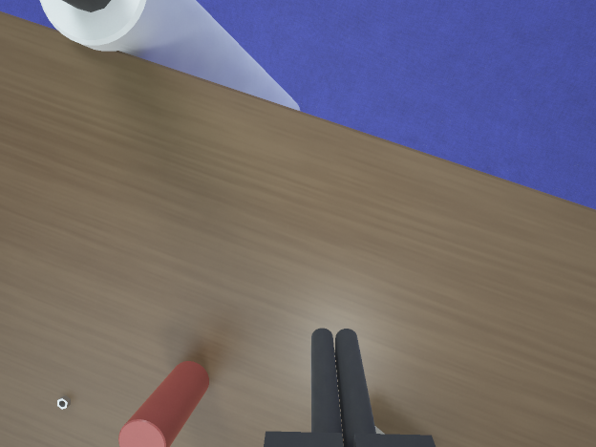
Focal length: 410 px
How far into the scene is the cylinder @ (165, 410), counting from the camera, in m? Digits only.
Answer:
0.294
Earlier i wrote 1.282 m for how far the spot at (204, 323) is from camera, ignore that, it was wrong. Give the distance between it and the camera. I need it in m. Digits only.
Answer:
0.354
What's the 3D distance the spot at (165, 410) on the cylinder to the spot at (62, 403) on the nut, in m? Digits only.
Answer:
0.156
